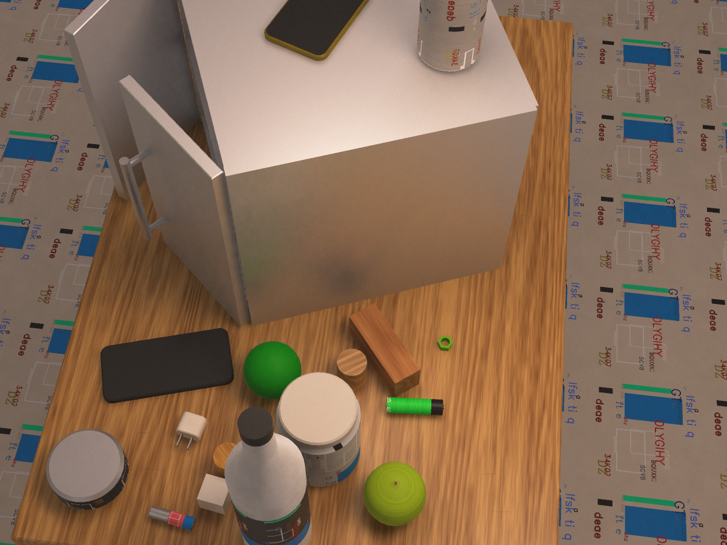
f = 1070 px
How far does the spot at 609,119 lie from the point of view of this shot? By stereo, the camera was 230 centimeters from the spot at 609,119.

230 centimeters.

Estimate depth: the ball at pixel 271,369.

109.6 centimeters.

